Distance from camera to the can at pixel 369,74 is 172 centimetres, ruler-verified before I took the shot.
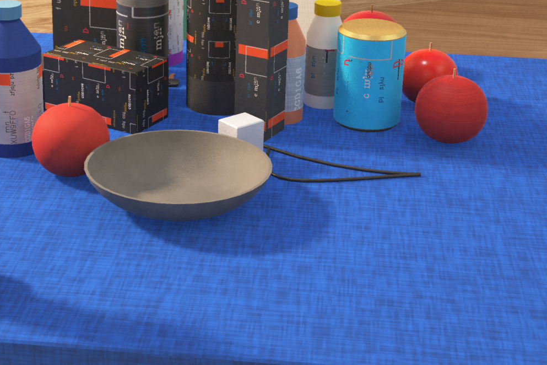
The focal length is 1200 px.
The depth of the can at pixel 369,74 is 172 centimetres.
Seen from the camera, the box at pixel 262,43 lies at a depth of 166.4 centimetres.
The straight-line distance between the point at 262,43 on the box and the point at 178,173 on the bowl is 22.7 centimetres.
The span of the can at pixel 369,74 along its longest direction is 16.7 centimetres.
